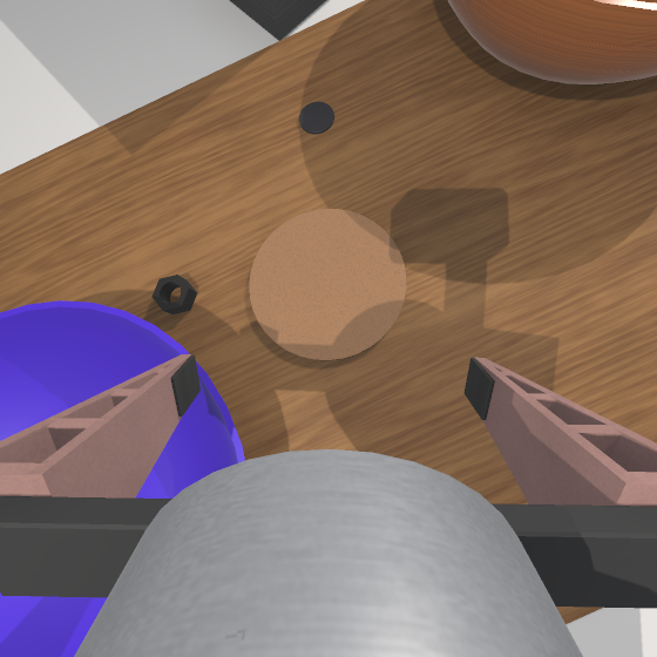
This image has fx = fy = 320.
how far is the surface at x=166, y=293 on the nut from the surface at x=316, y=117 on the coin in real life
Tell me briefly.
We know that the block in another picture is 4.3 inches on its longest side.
Roughly 5.6 inches.
